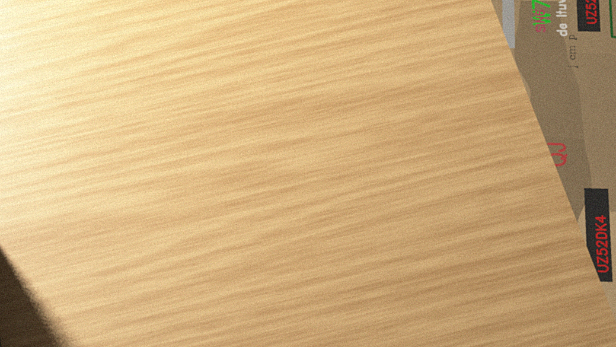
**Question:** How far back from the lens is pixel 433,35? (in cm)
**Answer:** 75.4

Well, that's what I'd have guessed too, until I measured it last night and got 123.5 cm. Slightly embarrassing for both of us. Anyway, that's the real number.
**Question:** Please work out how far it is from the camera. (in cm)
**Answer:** 123.5

